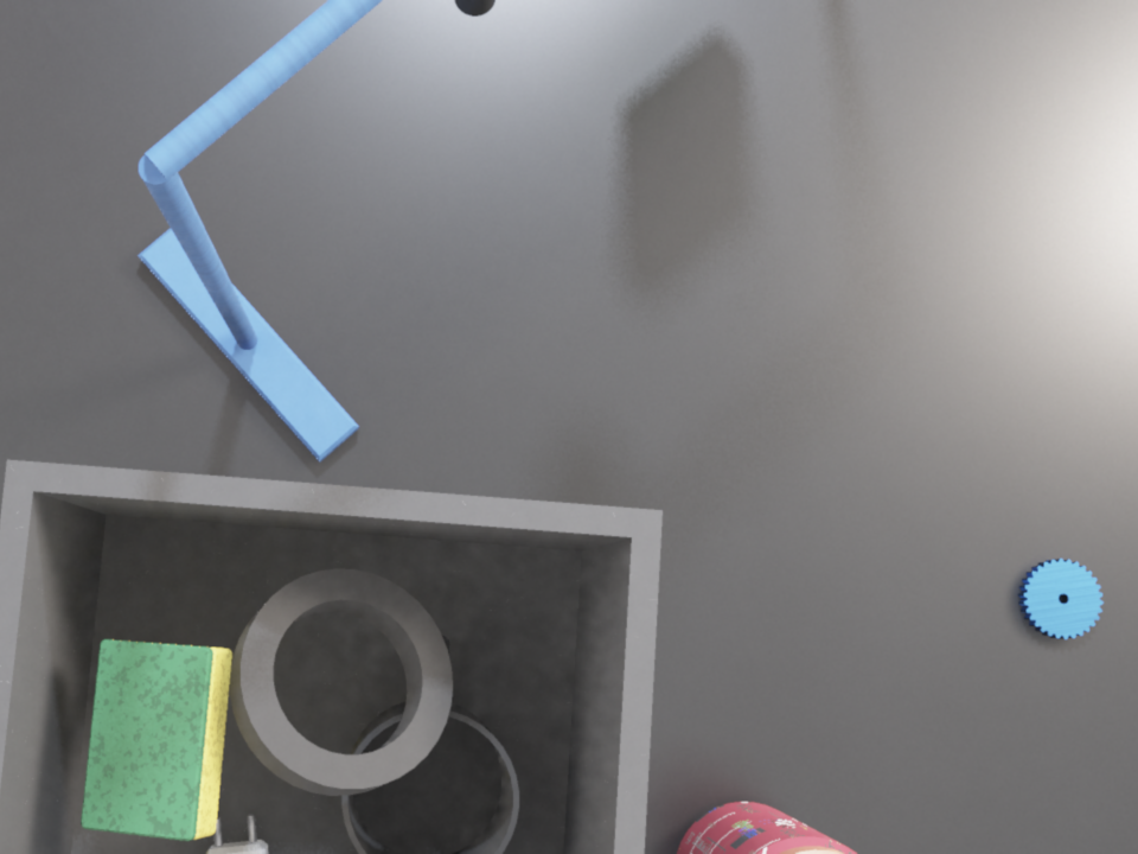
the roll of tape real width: 11.1 cm
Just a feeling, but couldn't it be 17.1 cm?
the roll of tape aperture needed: 11.1 cm
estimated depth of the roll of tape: 70.3 cm
